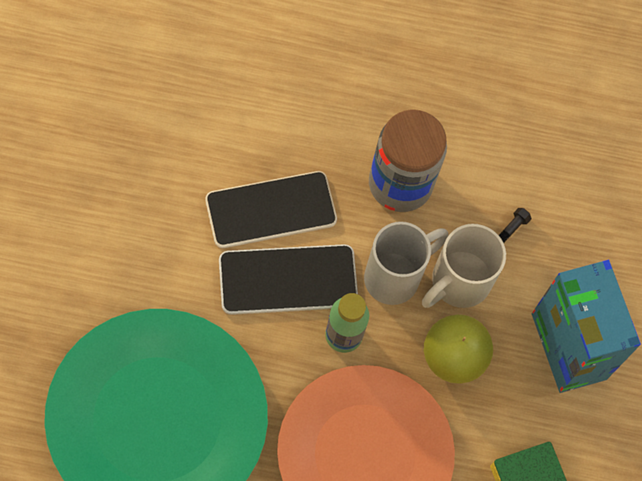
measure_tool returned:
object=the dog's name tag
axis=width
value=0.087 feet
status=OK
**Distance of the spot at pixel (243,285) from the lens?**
About 6 feet.

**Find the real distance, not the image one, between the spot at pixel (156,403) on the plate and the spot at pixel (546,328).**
About 1.5 feet, straight-line.

